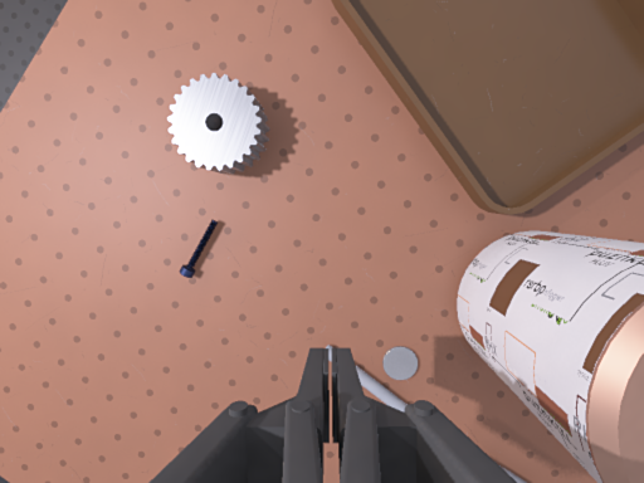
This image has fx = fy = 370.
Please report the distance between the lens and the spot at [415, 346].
7.8in.

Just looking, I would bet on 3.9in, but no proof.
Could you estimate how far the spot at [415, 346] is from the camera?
7.8in.

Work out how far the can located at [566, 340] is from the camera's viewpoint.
4in.

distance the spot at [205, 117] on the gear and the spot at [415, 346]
6.2in.

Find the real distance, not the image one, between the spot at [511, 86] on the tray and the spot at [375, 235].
3.9in.

